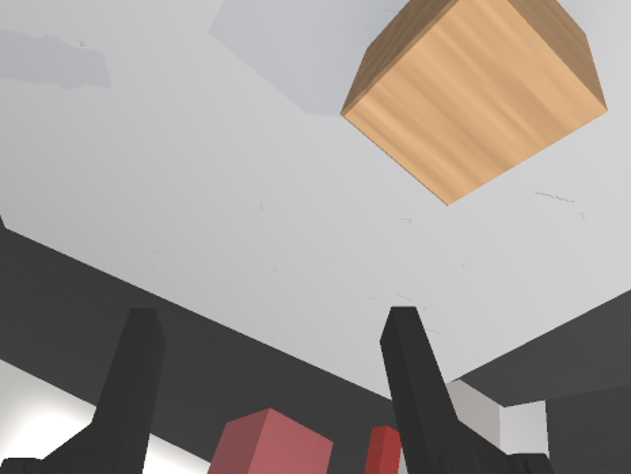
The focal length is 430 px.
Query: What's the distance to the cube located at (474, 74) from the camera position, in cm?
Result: 13.7 centimeters
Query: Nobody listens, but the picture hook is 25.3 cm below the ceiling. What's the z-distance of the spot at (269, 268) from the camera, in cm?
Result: 32.7 centimeters
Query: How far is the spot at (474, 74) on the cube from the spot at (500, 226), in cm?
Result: 12.9 centimeters
